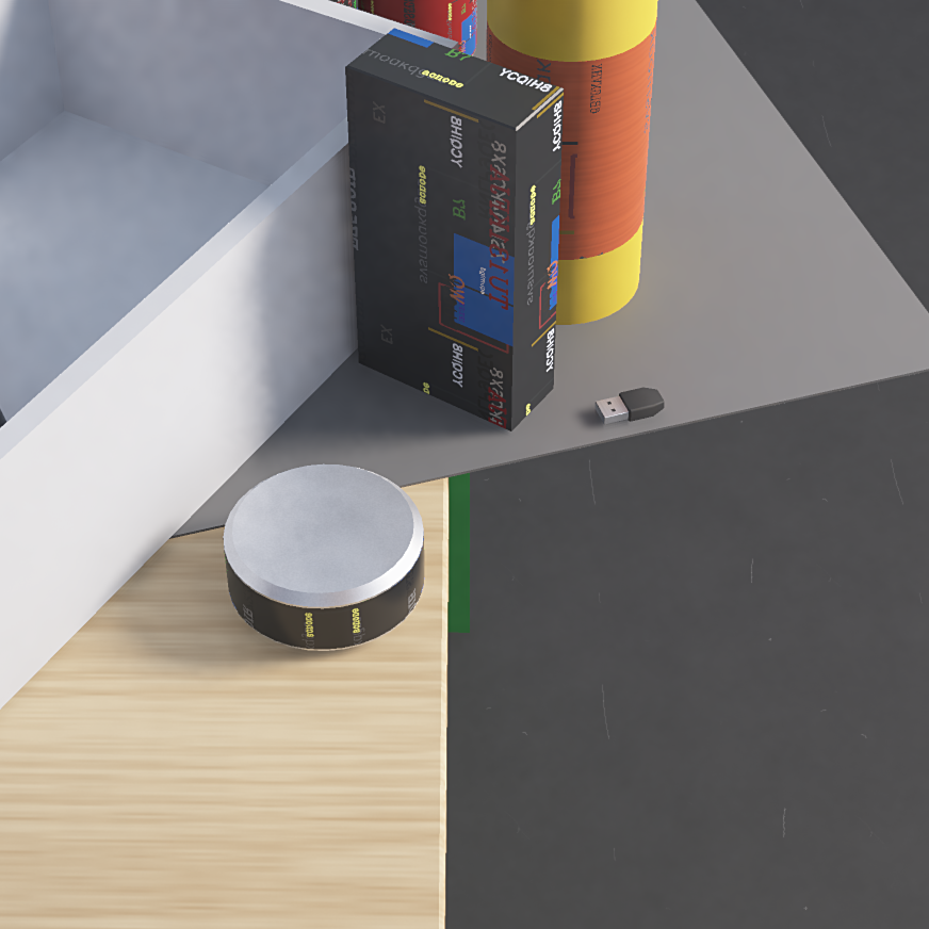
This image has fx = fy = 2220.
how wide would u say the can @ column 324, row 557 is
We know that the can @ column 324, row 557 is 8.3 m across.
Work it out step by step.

8.3 m can't be right, so I'll go by the picture.
Distance ≈ 93.0 cm
Opposite edges: (225, 560), (423, 554)
Span in the image = √((423 − 225)² + (560 − 554)²) = 198 px
Actual span = distance × span in the image ÷ focal length = 93.0 × 198 ÷ 2220 = 8.3 cm
